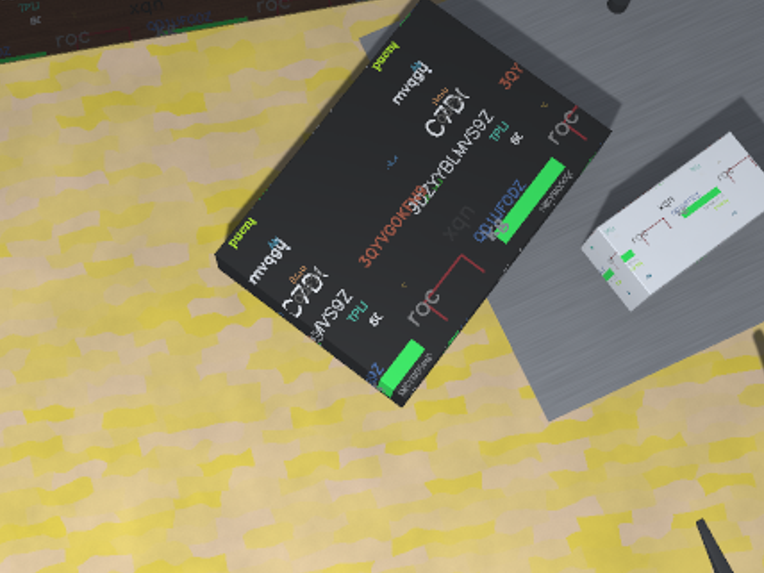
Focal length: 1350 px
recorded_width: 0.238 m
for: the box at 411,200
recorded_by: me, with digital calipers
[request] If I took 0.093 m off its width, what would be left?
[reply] 0.145 m
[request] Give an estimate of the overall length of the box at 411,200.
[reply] approximately 0.354 m
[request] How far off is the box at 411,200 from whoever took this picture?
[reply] approximately 1.356 m
